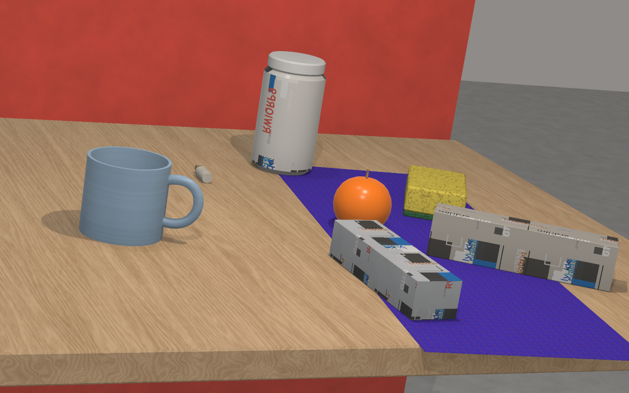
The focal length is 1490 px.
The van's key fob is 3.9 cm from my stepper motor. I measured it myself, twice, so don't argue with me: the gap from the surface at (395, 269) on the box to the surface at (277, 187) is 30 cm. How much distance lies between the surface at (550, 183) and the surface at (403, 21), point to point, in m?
2.57 meters
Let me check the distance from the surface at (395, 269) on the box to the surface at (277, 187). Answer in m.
Based on your figure, 0.3 meters.
